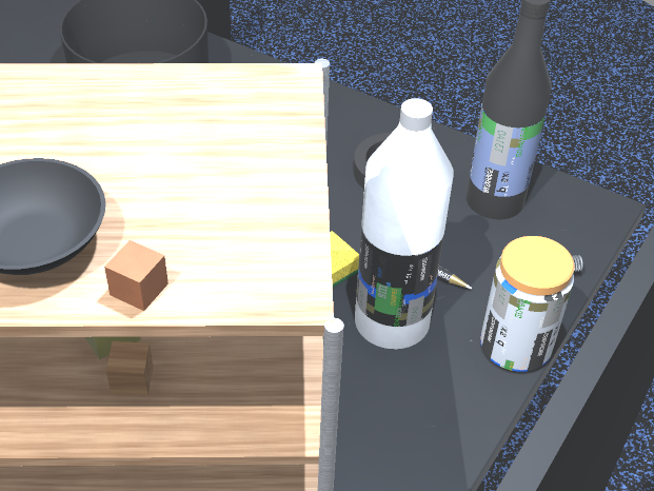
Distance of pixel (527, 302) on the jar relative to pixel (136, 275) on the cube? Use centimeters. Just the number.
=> 57
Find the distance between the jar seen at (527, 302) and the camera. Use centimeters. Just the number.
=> 108
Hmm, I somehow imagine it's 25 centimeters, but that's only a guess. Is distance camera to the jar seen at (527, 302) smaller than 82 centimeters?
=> no
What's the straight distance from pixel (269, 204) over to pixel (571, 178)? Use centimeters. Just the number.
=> 79
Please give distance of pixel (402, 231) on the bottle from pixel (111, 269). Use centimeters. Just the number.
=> 48
